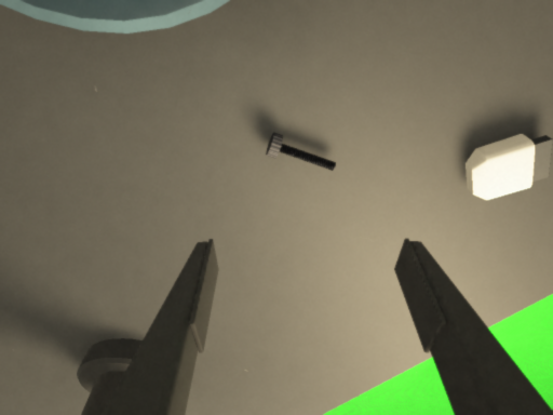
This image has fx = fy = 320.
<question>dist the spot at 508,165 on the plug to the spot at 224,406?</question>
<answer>368 millimeters.</answer>
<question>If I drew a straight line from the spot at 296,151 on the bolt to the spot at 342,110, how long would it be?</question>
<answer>30 millimeters.</answer>
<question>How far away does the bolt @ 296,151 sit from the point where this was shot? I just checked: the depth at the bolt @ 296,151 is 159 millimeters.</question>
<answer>159 millimeters.</answer>
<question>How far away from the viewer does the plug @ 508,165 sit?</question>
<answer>158 millimeters.</answer>
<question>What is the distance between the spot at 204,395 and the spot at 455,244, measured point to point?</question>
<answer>300 millimeters.</answer>
